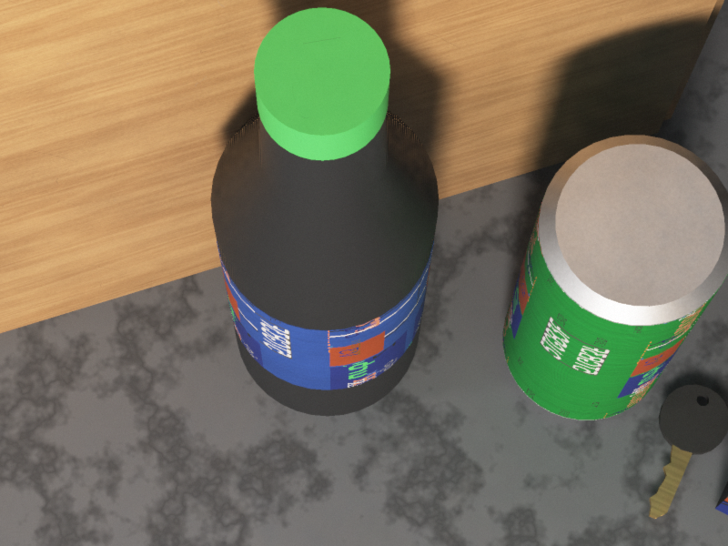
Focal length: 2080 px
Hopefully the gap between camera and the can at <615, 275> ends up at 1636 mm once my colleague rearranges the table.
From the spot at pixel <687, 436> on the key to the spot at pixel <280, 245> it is 202 mm.
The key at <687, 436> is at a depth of 667 mm.
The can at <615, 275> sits 545 mm from the camera.
